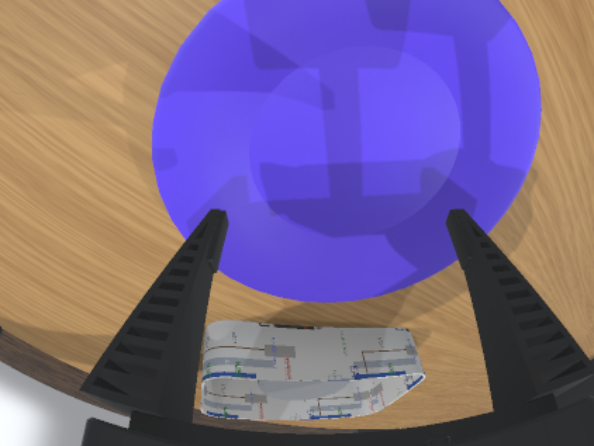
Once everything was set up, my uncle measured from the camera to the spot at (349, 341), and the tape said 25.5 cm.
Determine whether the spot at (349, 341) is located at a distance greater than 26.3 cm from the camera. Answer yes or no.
no
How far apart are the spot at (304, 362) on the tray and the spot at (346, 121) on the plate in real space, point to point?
17.7 cm
